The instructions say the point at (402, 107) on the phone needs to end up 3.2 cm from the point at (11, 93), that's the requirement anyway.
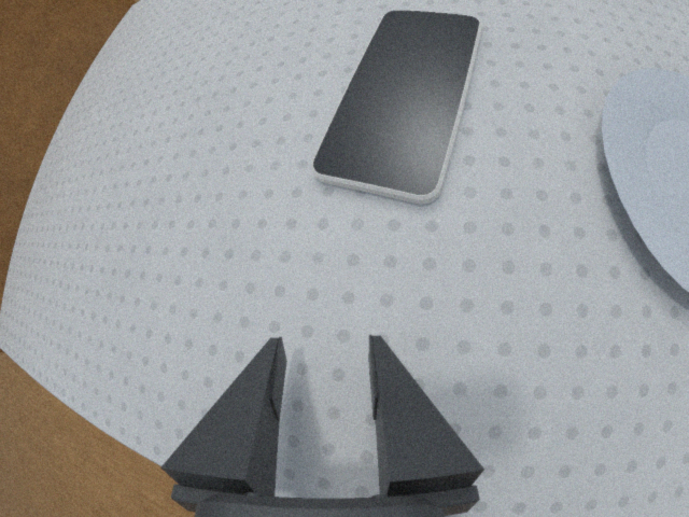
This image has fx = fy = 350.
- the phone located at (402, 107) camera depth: 18.4 cm
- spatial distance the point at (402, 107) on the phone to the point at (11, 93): 53.2 cm
